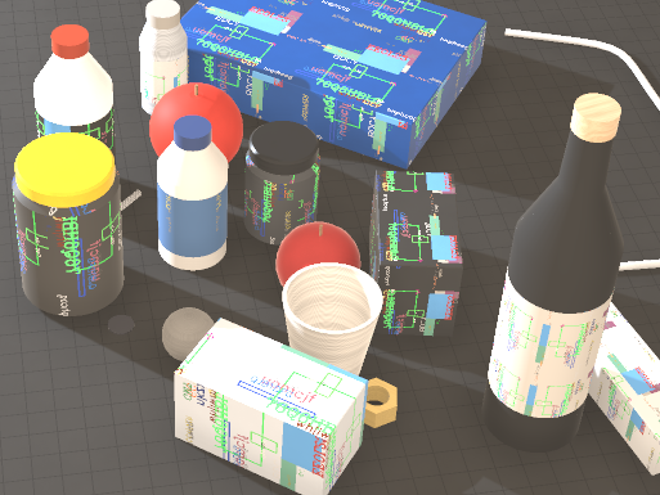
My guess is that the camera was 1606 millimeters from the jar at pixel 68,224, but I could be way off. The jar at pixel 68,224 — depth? Around 1207 millimeters
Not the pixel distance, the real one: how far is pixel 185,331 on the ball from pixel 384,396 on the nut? Around 161 millimeters
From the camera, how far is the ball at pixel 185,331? Around 1225 millimeters
